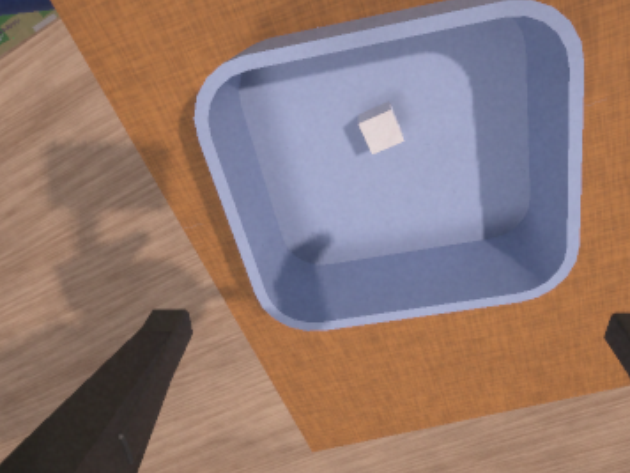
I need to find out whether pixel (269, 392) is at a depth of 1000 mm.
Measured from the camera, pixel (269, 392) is 422 mm away.
